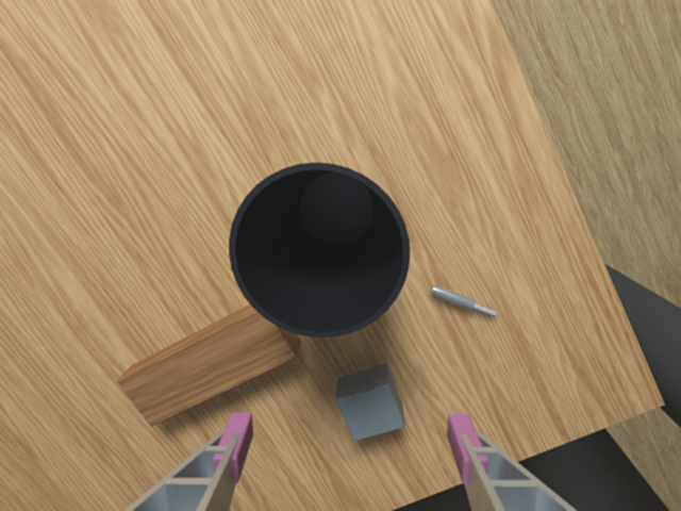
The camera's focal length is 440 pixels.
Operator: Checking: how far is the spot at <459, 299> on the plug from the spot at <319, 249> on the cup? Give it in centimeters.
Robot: ~10.4cm.
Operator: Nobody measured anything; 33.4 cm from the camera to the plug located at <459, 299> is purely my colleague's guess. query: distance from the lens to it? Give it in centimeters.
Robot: ~30.6cm.
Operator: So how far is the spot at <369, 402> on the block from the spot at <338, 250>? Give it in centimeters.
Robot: ~11.1cm.
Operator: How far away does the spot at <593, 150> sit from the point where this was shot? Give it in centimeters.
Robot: ~107.8cm.
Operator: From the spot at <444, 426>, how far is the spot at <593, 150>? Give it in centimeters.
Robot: ~99.2cm.
